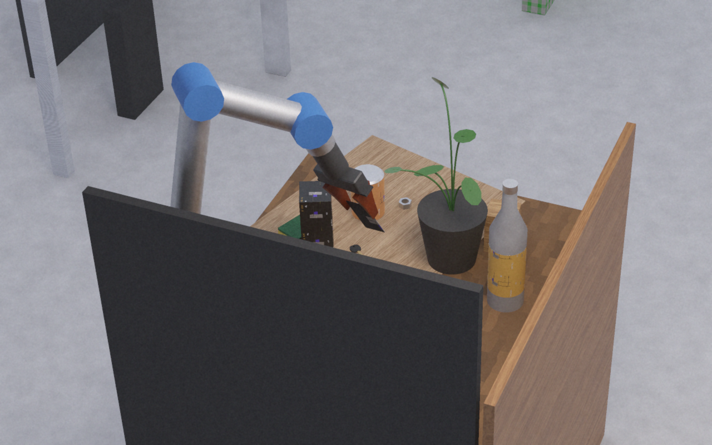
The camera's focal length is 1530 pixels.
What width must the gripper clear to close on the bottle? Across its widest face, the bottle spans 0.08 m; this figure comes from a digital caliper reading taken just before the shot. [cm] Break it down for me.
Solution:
Real span: about 8.0 cm (from the question)
No estimate is needed, so the answer is 8.0 cm.
